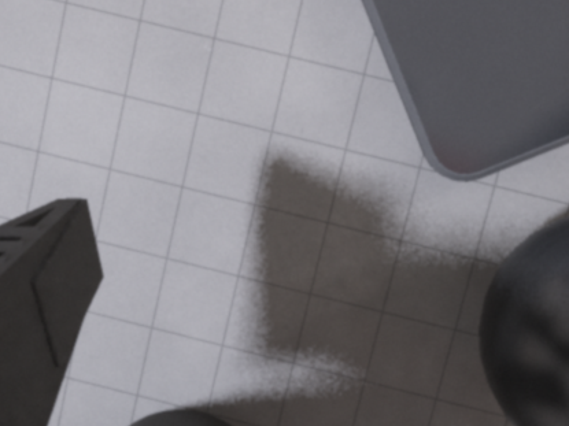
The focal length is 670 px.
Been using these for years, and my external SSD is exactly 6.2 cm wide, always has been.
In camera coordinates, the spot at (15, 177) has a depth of 18 cm.
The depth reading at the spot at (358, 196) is 17.1 cm.
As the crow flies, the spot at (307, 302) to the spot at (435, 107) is 6 cm.
